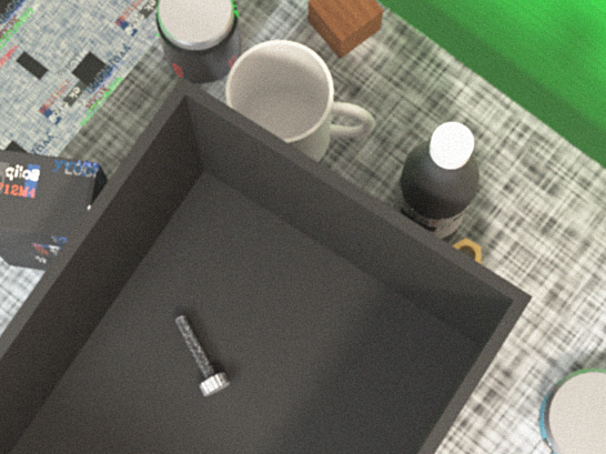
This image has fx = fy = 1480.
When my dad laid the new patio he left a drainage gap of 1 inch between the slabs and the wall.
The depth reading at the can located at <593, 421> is 47.9 inches.
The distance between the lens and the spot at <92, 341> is 49.7 inches.
